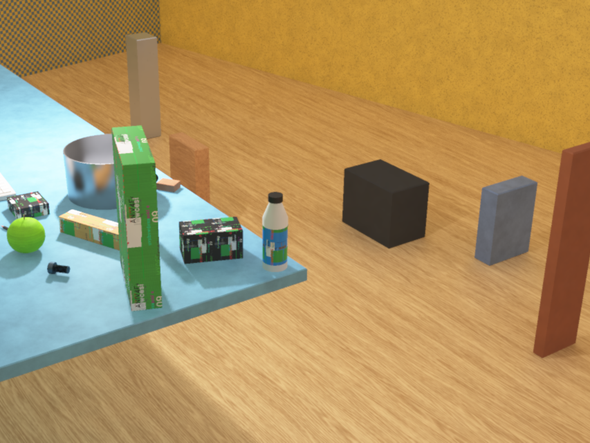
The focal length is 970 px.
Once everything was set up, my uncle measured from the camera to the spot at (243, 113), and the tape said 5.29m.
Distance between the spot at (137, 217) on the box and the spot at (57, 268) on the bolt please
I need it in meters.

I get 0.29m.

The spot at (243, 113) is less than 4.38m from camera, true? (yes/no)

No.

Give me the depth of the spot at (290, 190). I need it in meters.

The camera is 4.34m from the spot at (290, 190).

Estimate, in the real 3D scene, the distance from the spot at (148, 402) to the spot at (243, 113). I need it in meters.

2.66m

